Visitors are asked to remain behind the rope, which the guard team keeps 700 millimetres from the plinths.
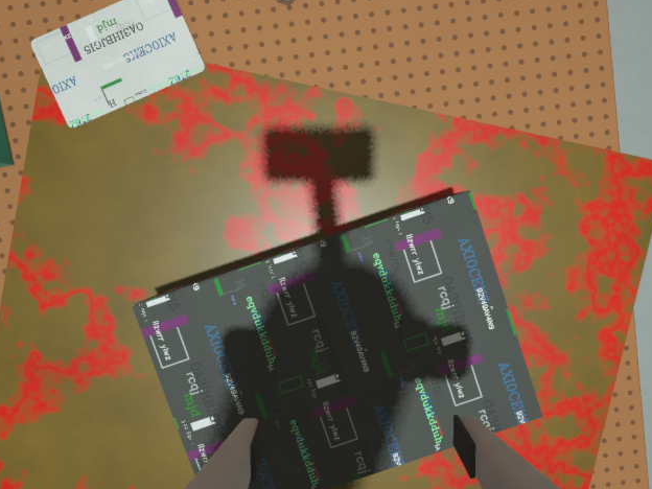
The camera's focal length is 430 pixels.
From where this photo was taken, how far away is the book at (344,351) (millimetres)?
224 millimetres.
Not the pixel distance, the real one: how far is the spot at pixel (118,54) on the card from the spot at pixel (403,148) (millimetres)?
173 millimetres.
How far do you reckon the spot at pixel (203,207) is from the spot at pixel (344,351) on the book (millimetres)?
117 millimetres.
